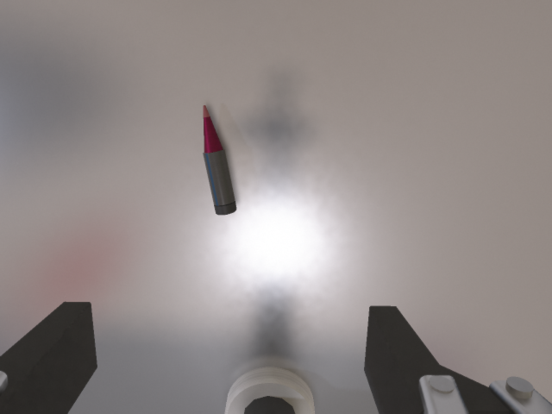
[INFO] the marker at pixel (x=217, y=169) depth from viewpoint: 34.9 cm
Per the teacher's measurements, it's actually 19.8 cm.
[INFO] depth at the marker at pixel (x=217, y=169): 19.8 cm
